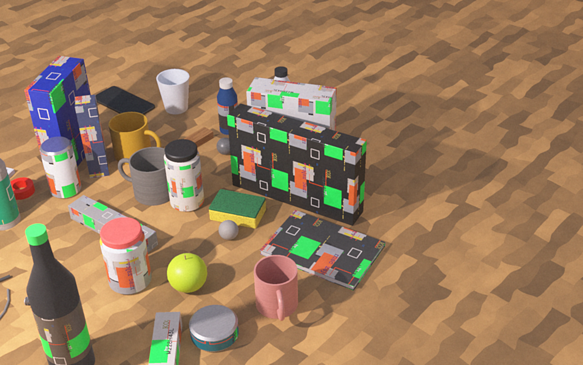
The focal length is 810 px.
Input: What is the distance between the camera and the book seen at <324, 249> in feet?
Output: Somewhere near 5.2 ft.
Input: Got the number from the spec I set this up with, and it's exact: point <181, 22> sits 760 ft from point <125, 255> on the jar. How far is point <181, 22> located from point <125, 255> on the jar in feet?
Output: About 3.7 ft, going by the photo. Is 760 ft a typo?
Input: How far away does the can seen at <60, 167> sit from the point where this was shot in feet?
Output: Around 5.5 ft.
